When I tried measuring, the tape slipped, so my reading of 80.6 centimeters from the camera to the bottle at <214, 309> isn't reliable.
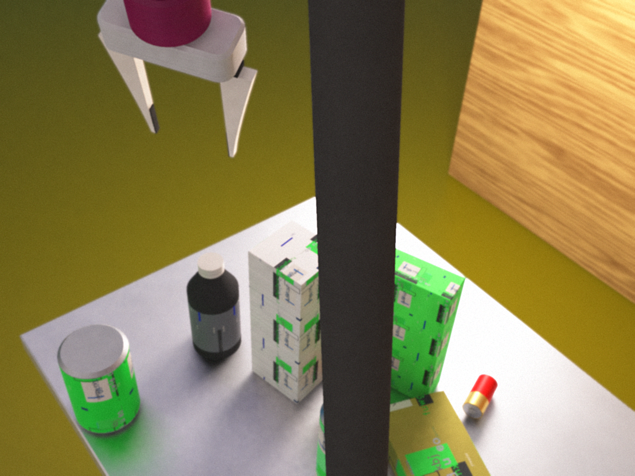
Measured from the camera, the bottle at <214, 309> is 84.8 centimeters away.
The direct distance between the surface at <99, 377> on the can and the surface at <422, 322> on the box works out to 34.5 centimeters.
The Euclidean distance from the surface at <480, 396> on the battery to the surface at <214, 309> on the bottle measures 32.6 centimeters.
